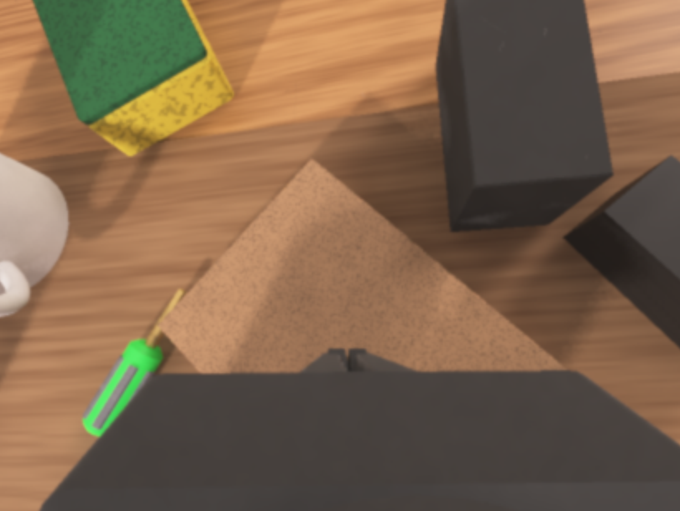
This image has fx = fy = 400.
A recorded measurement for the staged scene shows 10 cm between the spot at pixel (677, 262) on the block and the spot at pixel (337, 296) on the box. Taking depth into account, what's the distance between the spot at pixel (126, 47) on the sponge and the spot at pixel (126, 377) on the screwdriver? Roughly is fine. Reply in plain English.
The direct distance between the spot at pixel (126, 47) on the sponge and the spot at pixel (126, 377) on the screwdriver works out to 13 cm.
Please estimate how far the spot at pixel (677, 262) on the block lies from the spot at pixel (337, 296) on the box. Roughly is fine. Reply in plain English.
The segment joining the spot at pixel (677, 262) on the block and the spot at pixel (337, 296) on the box has a length of 10 cm.
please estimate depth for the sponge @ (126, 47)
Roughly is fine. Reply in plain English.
Relative to the camera, the sponge @ (126, 47) sits at a depth of 16 cm.
